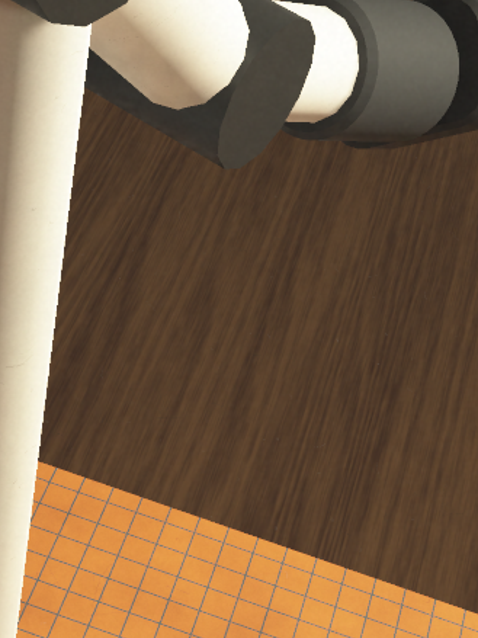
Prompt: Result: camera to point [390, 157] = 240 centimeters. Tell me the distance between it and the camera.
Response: 240 centimeters

